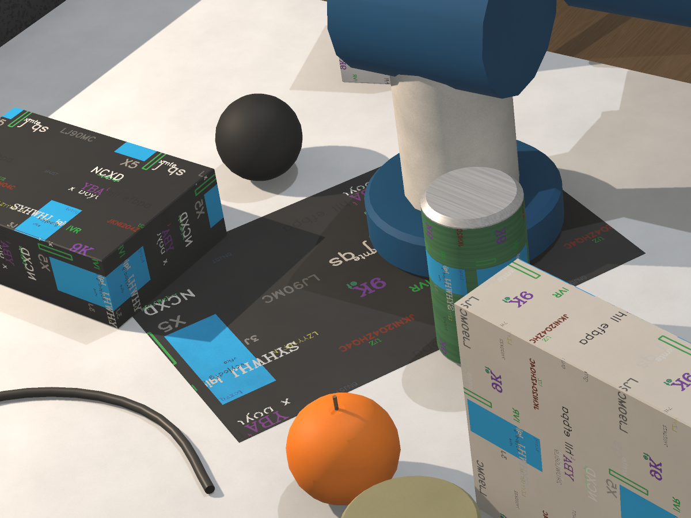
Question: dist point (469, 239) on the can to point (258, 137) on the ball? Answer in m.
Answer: approx. 0.29 meters

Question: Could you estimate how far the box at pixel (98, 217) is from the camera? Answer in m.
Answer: approx. 1.38 meters

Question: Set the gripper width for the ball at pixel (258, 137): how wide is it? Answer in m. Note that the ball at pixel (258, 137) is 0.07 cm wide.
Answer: That 0.07 cm doesn't fit this picture. I'd estimate 0.07 meters.

